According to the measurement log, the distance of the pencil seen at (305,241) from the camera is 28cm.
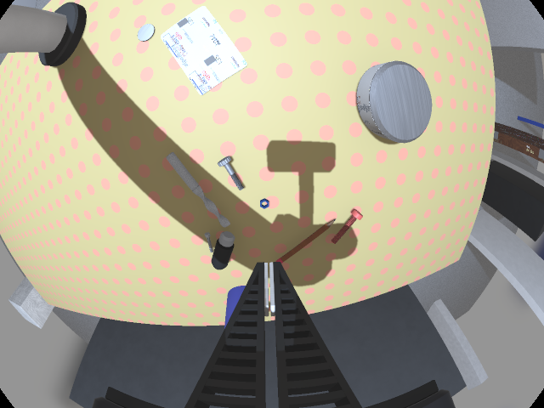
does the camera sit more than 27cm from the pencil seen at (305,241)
Yep

